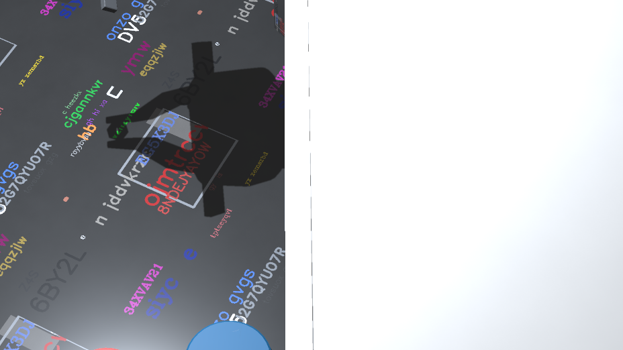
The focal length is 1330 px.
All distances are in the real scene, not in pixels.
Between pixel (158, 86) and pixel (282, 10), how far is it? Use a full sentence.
Pixel (282, 10) and pixel (158, 86) are 0.161 meters apart.

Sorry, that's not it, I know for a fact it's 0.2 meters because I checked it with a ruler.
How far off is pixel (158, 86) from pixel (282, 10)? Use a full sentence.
Measured point to point, pixel (282, 10) and pixel (158, 86) are 0.2 meters apart.

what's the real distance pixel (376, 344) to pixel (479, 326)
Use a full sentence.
The straight-line distance between pixel (376, 344) and pixel (479, 326) is 0.076 meters.

